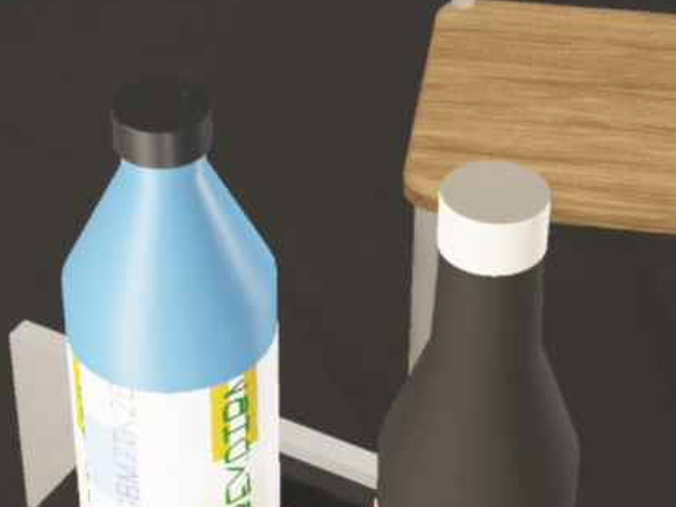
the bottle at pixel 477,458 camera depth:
25 inches
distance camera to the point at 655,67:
103 inches
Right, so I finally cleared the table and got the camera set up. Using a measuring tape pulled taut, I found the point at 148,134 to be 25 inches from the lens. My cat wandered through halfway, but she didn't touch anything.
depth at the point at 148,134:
25 inches
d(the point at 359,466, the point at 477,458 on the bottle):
35 inches
